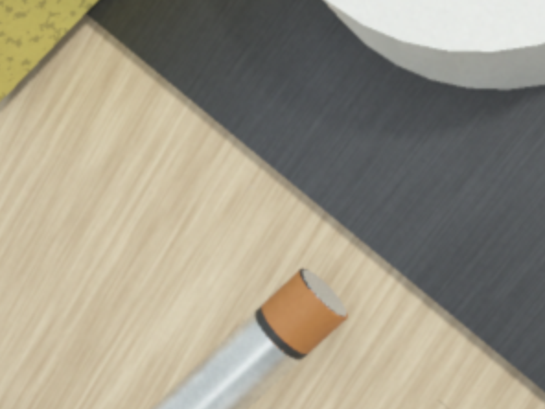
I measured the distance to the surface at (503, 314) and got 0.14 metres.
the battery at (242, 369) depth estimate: 0.148 metres.
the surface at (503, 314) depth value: 0.14 metres.
